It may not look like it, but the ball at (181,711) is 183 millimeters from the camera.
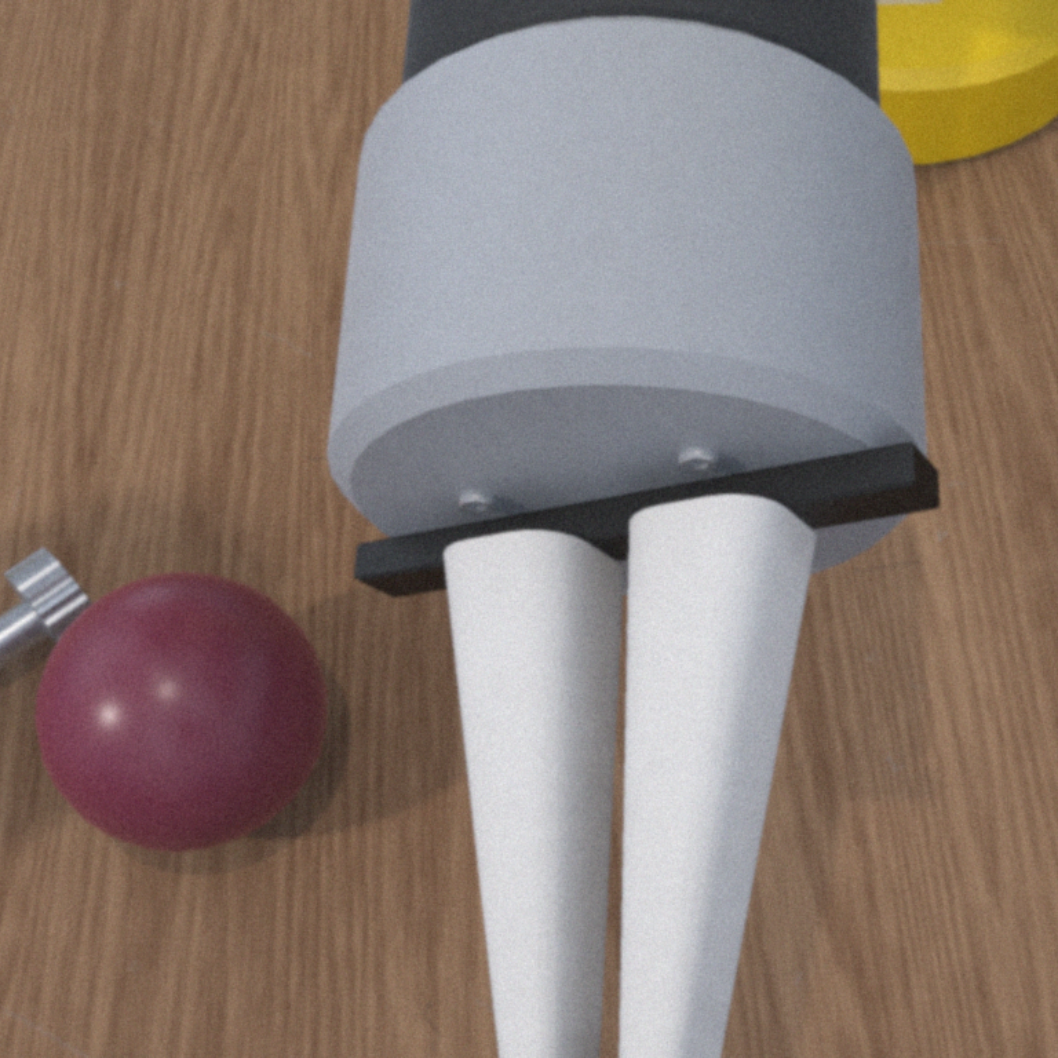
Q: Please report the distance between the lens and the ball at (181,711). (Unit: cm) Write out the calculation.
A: Depth ≈ 18.3 cm, as given
So the depth is 18.3 cm.
